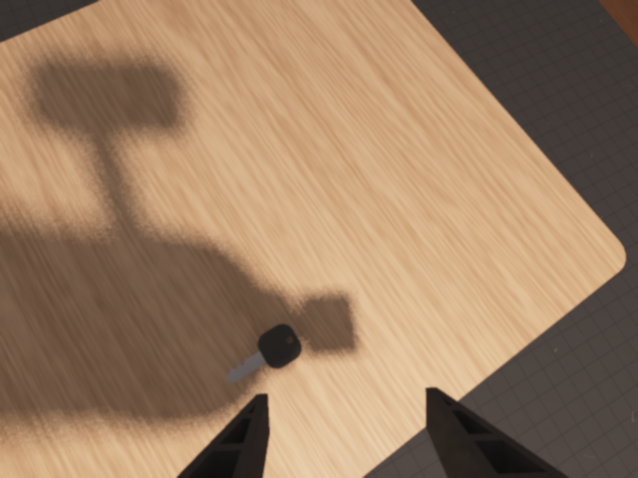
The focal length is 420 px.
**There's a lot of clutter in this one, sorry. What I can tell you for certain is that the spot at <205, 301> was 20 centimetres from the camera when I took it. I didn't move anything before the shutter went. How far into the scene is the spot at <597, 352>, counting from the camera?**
20.7 centimetres.

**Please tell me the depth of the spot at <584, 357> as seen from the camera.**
20.6 centimetres.

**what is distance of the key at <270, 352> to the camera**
19.3 centimetres.

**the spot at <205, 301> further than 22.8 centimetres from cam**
No.

